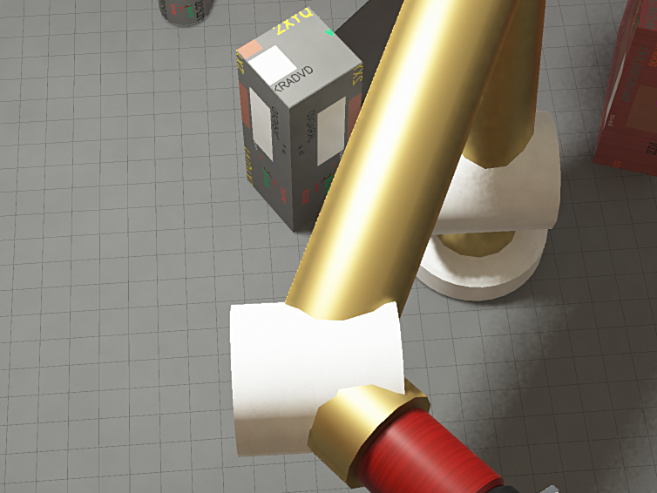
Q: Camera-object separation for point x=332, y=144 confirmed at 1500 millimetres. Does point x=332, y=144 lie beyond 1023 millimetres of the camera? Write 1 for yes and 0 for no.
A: 1
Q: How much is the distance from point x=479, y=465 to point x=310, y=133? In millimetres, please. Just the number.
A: 486
